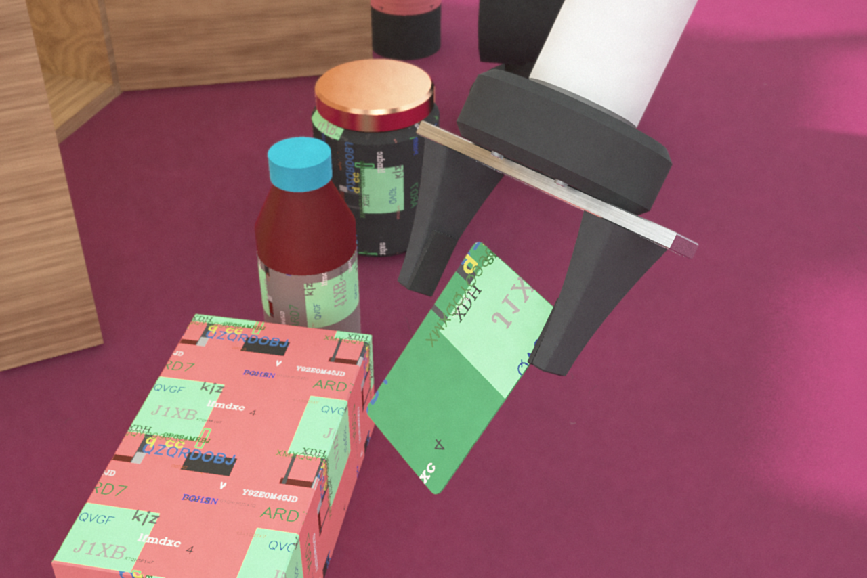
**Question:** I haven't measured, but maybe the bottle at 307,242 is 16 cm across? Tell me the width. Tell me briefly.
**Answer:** The bottle at 307,242: about 4.9 cm.

